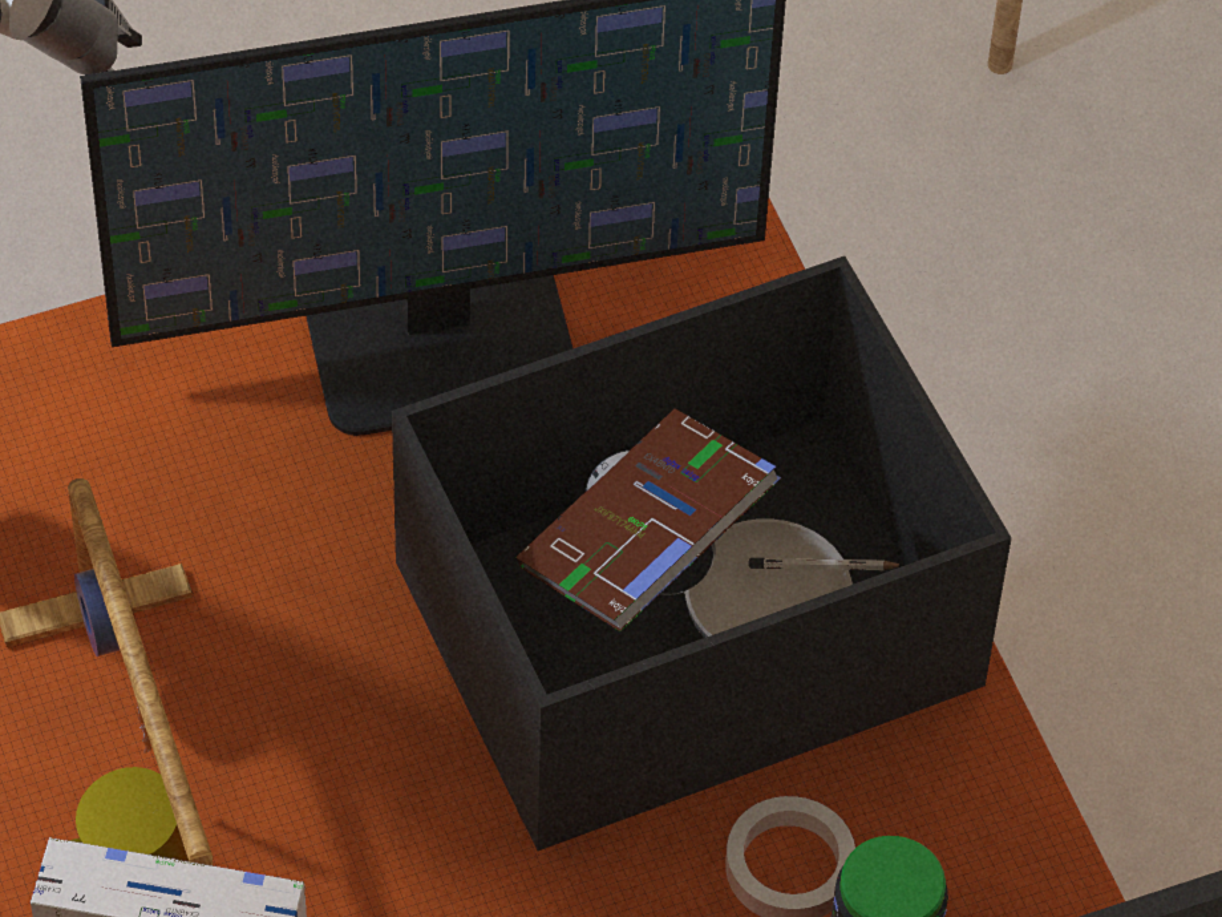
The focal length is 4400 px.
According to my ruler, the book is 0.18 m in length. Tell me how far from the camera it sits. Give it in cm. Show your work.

True span = 18.0 cm (from the question)
Edges: (566, 596), (730, 440)
Span in the image = sqrt((730 - 566)**2 + (596 - 440)**2) = 226 px
Depth = focal length * true span / span in the image = 4400 * 18.0 / 226 = 350.4 cm
